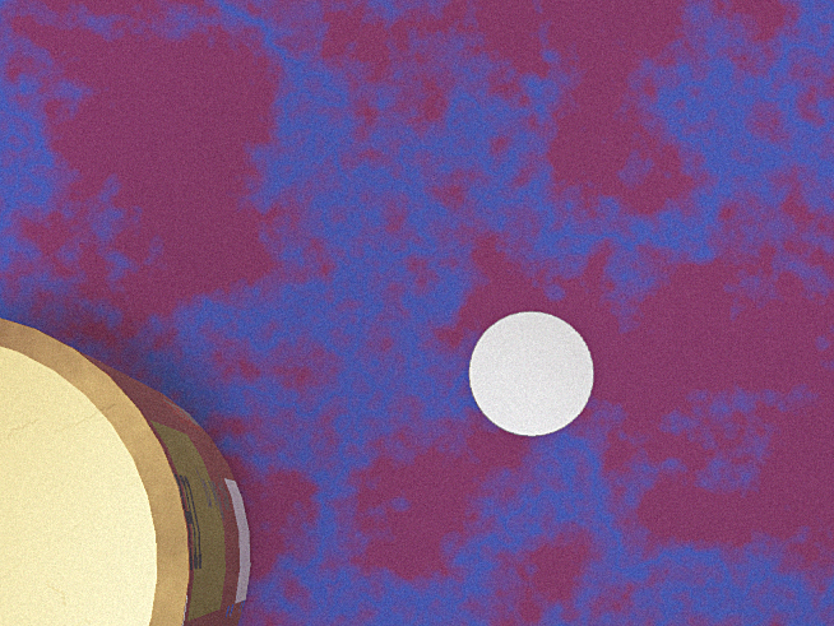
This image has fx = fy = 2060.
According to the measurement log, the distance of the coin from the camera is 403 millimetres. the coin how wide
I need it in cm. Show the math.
Distance ≈ 40.3 cm (as stated)
Edge pixels: (487, 330), (574, 417)
Apparent size = √((574 − 487)² + (417 − 330)²) = 123 px
Actual size = distance × apparent size / focal length = 40.3 × 123 / 2060 = 2.4 cm
